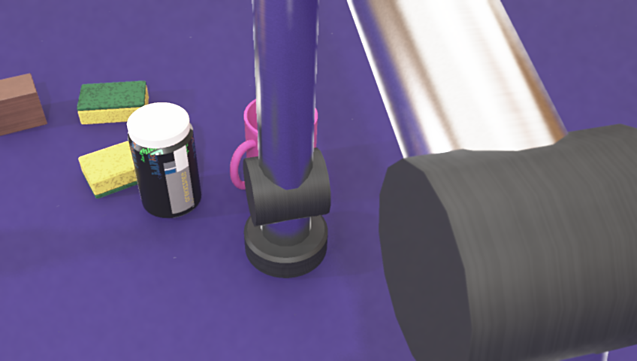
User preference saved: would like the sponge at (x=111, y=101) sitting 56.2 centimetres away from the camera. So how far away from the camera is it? Measured from the camera, the sponge at (x=111, y=101) is 90.2 centimetres away.
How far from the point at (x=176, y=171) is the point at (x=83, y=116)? The direct distance between the point at (x=83, y=116) and the point at (x=176, y=171) works out to 25.5 centimetres.
